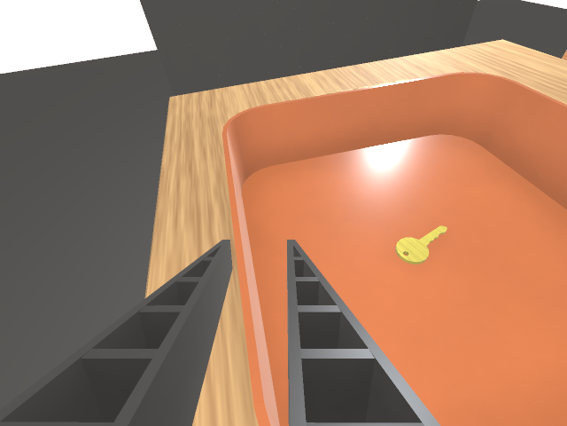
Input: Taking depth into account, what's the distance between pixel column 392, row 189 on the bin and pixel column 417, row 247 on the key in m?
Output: 0.071m
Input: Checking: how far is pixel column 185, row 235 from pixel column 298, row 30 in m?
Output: 0.502m
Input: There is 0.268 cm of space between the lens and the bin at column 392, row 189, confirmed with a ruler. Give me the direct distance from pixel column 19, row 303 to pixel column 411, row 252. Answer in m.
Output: 1.642m
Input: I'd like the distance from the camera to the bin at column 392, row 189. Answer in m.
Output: It looks closer to 0.268m, so I'd double-check that 0.268 cm.
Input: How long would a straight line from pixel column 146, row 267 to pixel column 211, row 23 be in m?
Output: 1.109m
